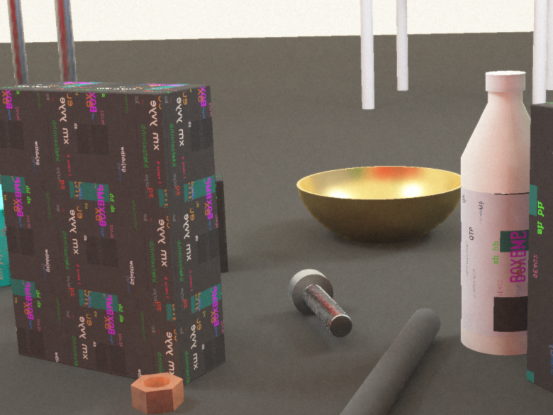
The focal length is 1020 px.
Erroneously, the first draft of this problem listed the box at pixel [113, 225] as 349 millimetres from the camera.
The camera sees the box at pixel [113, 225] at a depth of 758 millimetres.
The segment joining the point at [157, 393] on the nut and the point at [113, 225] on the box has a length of 131 millimetres.
